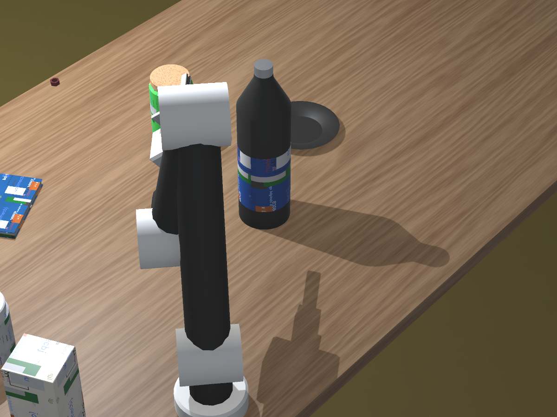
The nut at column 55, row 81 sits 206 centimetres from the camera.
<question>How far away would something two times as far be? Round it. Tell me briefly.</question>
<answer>Going by the figure you gave, it's 412 centimetres.</answer>
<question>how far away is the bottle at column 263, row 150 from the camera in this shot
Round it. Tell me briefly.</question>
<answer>The camera sees the bottle at column 263, row 150 at a depth of 171 centimetres.</answer>
